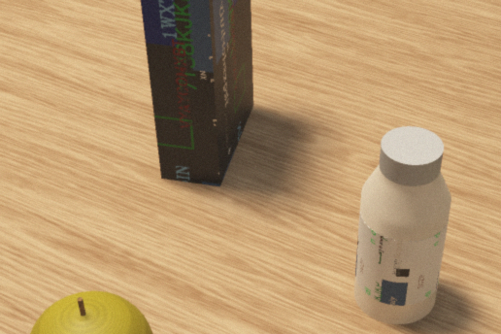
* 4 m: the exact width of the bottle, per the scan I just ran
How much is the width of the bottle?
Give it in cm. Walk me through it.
4 m can't be right, so I'll go by the picture.
Distance: about 46.3 cm
Edge pixels: (359, 221), (446, 229)
Size in pixels = sqrt((446 - 359)^2 + (229 - 221)^2) = 87 px
Focal length: about 930 px
True size = distance * size in pixels / focal length = 46.3 * 87 / 930 = 4.3 cm
